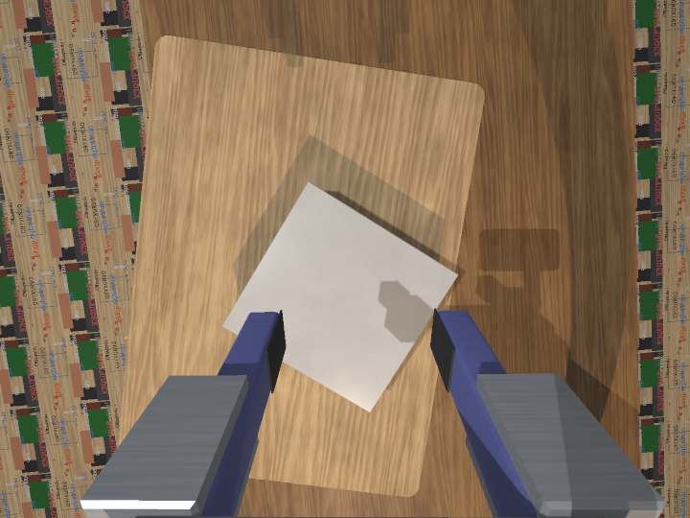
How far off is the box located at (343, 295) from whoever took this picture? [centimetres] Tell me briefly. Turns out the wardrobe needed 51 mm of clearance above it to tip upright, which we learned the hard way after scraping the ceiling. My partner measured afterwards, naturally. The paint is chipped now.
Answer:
About 30.6 centimeters from the camera.
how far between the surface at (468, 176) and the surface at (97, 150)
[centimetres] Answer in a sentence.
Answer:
It comes to 123.2 centimeters.
